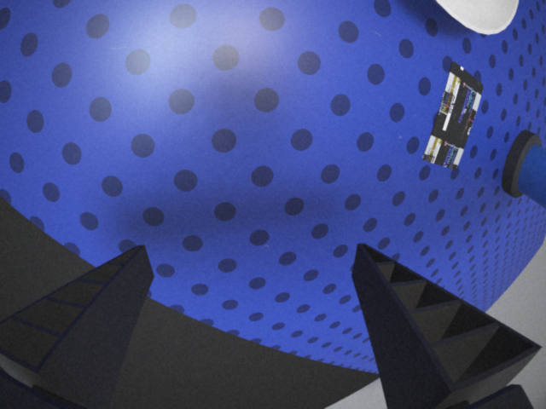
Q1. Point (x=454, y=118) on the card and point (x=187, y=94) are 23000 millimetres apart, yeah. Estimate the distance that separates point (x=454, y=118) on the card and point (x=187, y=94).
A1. I think there's been a mix-up: it looks like 201 millimetres, not 23000 millimetres.

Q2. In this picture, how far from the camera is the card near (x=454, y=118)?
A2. 172 millimetres

